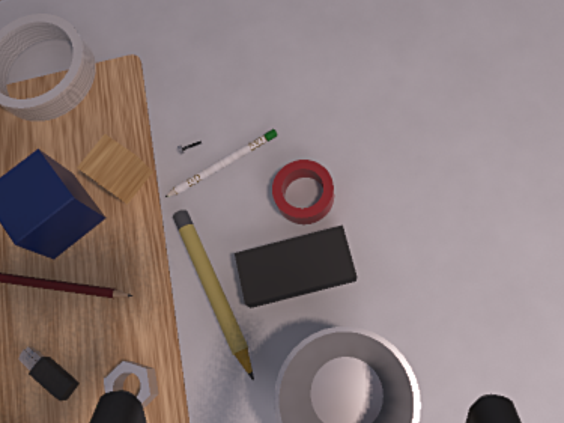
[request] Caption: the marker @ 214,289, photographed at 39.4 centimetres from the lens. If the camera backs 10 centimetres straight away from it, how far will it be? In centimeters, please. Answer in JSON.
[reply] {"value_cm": 49.4}
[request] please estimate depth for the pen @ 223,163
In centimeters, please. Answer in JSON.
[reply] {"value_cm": 43.1}
